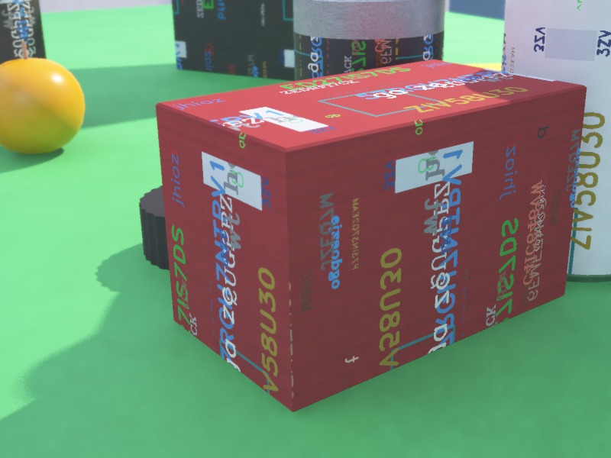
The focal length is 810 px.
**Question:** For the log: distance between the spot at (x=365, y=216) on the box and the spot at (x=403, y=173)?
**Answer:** approximately 0.7 inches

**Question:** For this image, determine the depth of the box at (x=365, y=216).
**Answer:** approximately 9.1 inches

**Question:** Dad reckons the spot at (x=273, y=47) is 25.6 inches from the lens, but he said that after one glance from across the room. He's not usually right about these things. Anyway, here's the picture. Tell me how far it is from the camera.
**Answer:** approximately 27.8 inches

